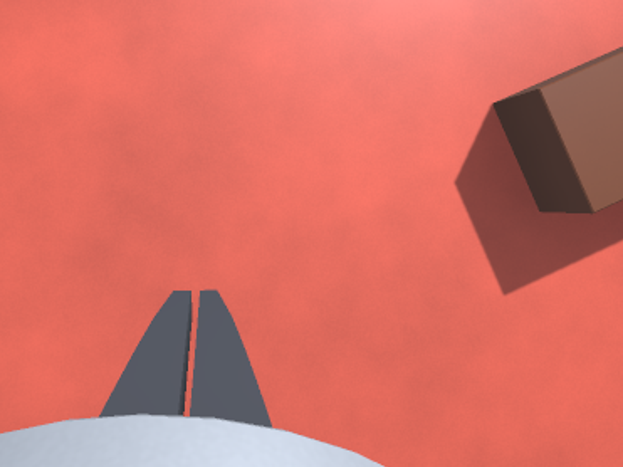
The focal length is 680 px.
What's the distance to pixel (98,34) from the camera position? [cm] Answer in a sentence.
Seen from the camera, pixel (98,34) lies at a depth of 24.1 cm.
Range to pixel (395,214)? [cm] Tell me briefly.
In camera coordinates, pixel (395,214) has a depth of 26.4 cm.
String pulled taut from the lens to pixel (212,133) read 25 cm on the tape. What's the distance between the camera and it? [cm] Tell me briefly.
Pixel (212,133) sits 25 cm from the camera.
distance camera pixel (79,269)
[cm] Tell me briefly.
The depth at pixel (79,269) is 24.4 cm.
